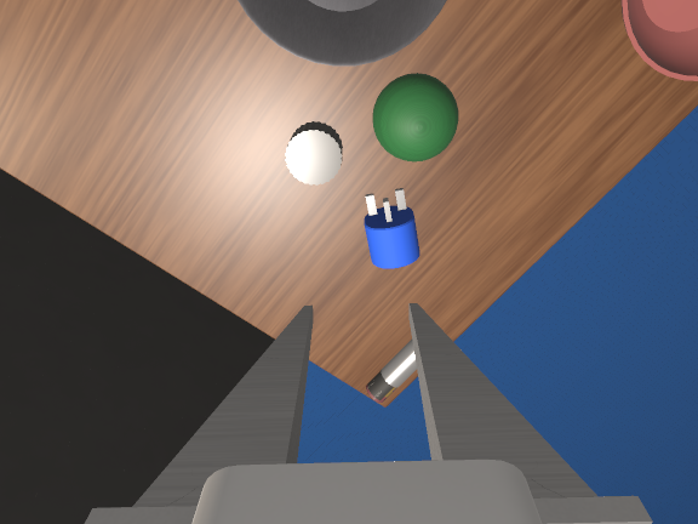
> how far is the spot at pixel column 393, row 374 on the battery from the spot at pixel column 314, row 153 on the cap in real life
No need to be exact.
roughly 0.2 metres
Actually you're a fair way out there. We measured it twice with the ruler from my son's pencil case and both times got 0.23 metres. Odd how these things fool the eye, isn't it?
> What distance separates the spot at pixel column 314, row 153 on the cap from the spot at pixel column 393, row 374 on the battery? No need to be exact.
0.23 metres
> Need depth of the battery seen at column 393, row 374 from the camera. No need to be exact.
roughly 0.52 metres
